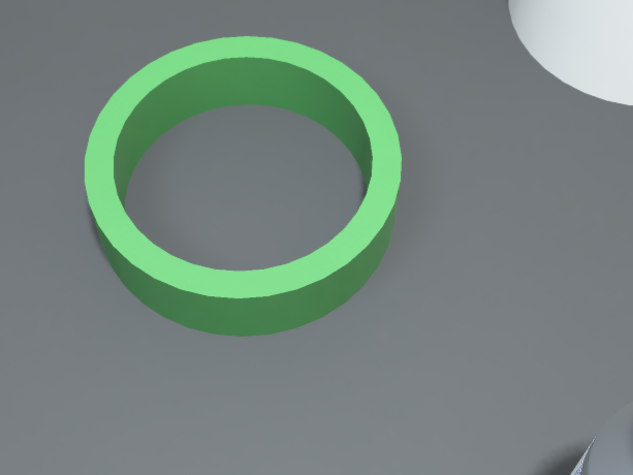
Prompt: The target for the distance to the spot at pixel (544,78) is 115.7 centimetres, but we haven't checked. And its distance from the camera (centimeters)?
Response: Approximately 36.6 centimetres.

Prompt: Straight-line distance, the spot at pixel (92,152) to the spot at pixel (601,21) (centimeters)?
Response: Approximately 15.9 centimetres.

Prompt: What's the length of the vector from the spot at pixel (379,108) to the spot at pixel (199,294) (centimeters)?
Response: Approximately 8.1 centimetres.

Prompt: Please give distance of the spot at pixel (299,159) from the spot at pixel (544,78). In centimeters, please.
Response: Approximately 8.8 centimetres.

